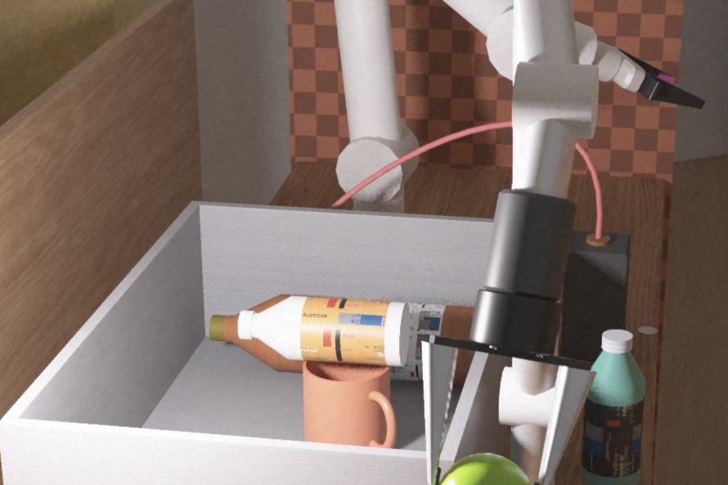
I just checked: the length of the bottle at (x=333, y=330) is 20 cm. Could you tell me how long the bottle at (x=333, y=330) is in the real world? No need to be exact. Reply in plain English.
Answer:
The longest visible dimension of the bottle at (x=333, y=330) is 20 cm.
